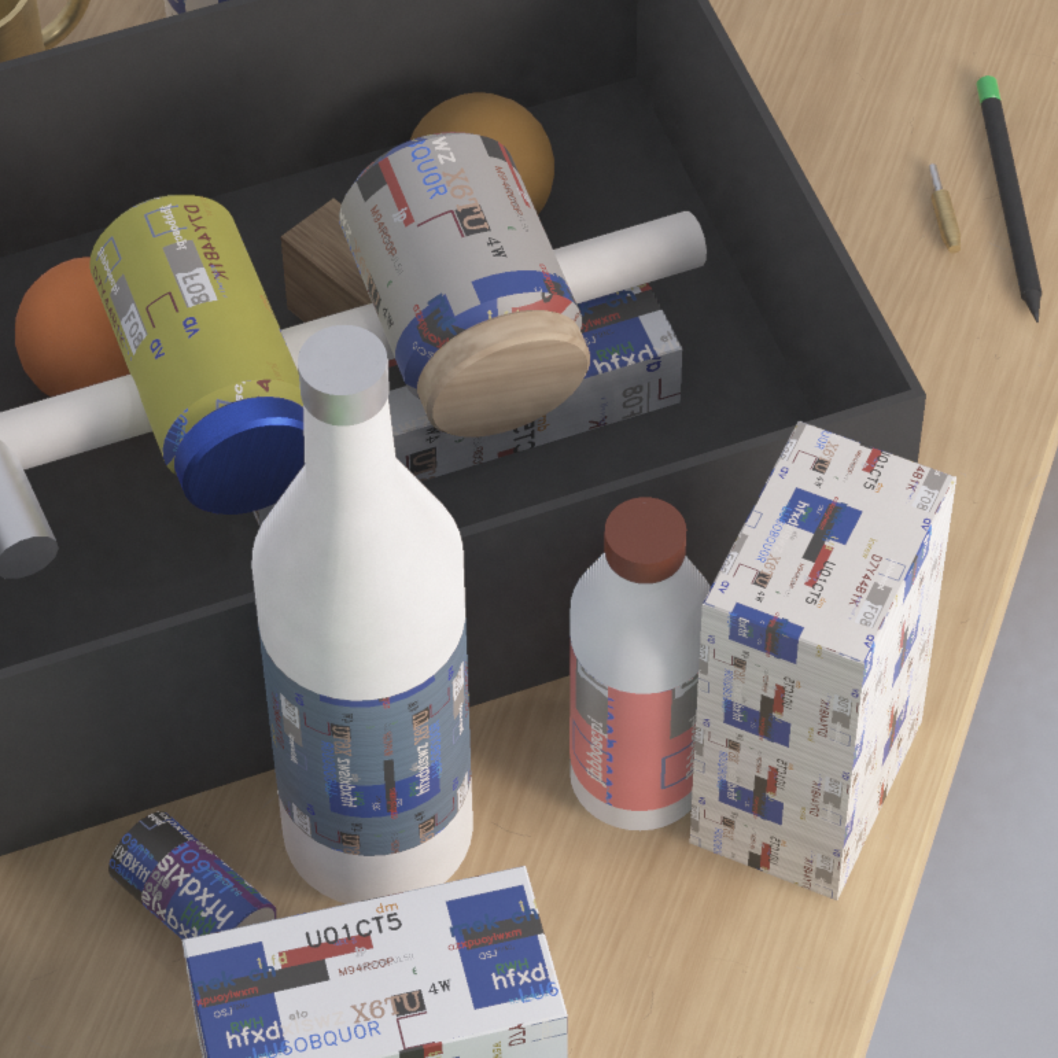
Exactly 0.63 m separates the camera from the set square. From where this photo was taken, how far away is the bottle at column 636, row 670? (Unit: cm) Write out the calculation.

Actual size ≈ 4.9 cm
Edges: (570, 657), (697, 668)
Size in the image = √((697 − 570)² + (668 − 657)²) = 127 px
Focal length ≈ 3750 px
Depth = focal length × actual size / size in the image = 3750 × 4.9 / 127 = 144.7 cm
